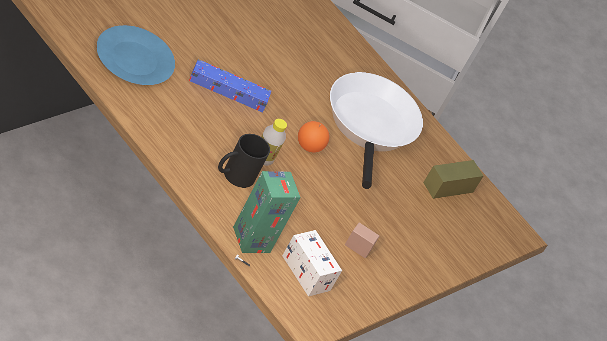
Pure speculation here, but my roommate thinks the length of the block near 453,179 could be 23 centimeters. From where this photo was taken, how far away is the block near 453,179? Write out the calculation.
Actual size ≈ 14.0 cm
Opposite edges: (424, 183), (482, 174)
Apparent size = sqrt((482 - 424)^2 + (183 - 174)^2) = 59 px
Focal length ≈ 2110 px
Depth = focal length * actual size / apparent size = 2110 * 14.0 / 59 = 500.7 cm
